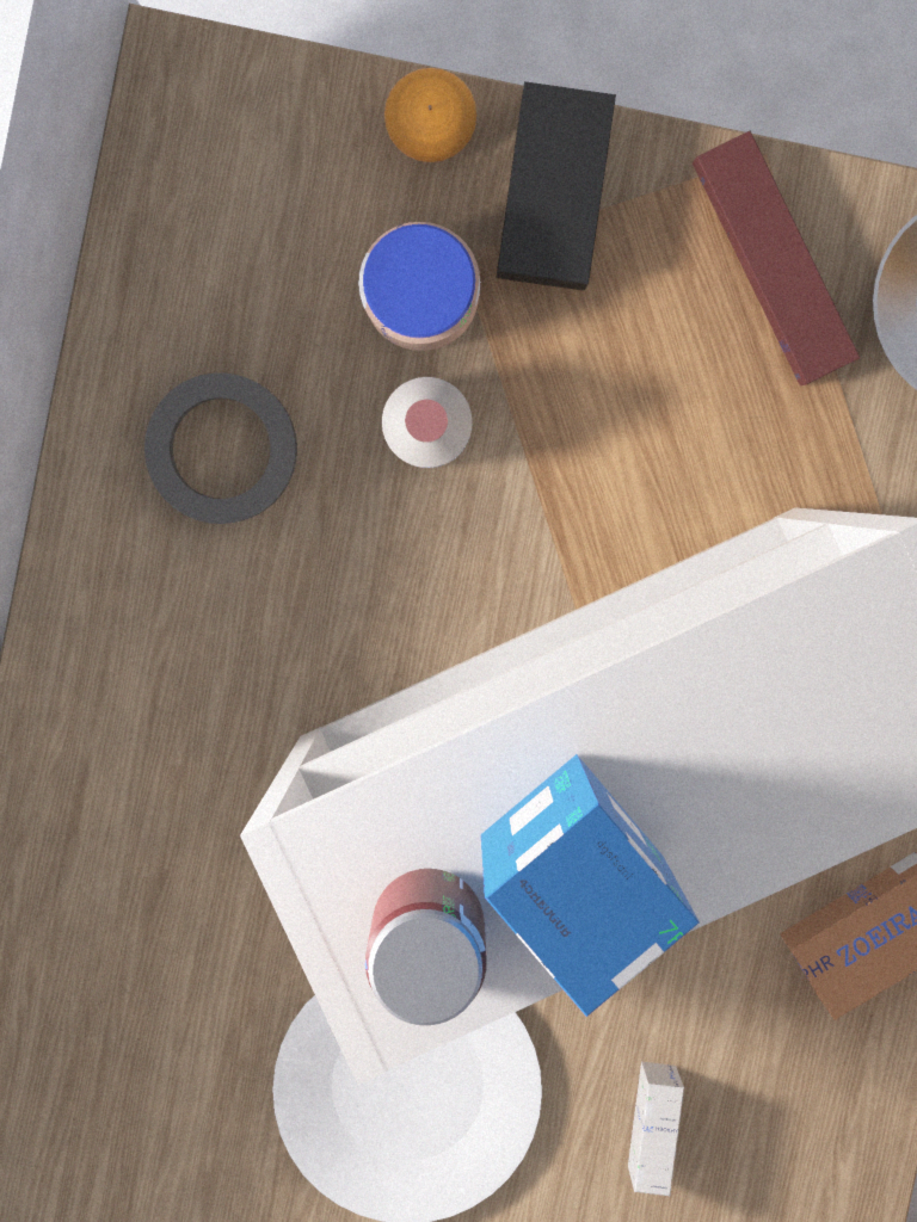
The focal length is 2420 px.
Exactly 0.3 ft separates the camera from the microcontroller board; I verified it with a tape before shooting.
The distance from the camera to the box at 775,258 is 5.9 ft.
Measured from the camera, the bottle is 5.6 ft away.
